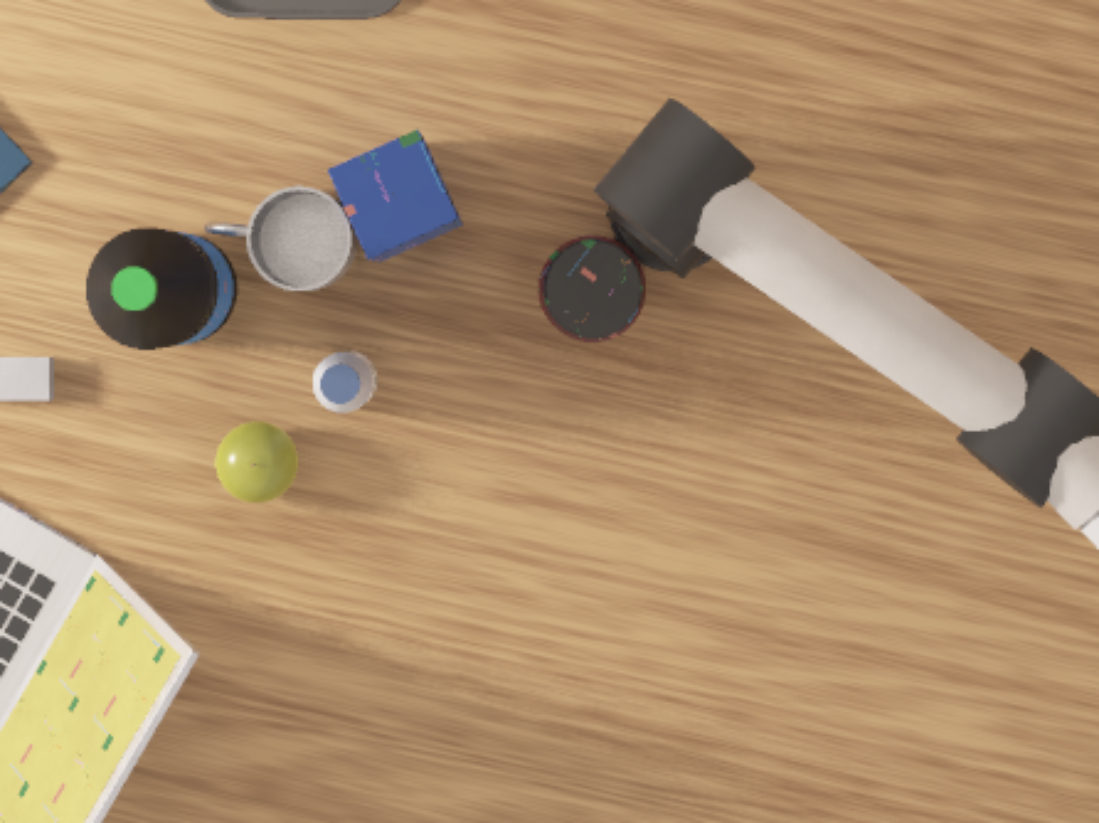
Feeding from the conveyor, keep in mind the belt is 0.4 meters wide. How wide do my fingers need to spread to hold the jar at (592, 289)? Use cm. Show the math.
Depth ≈ 229.1 cm
Edges: (538, 289), (644, 289)
Size in the image = 644 - 538 = 106 px
Focal length ≈ 3070 px
Real size = depth · size in the image / focal length = 229.1 · 106 / 3070 = 7.9 cm
